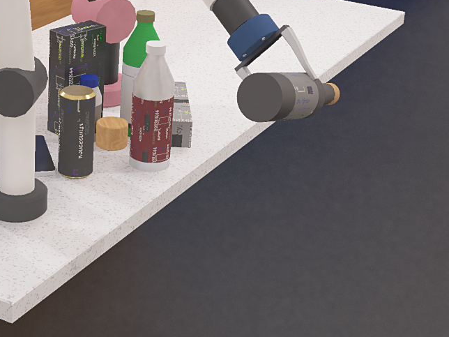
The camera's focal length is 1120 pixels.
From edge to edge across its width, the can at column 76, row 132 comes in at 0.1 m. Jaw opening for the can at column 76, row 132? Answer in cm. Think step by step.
Physical span = 10.0 cm (from the question)
There's nothing to calculate: the width is 10.0 cm.
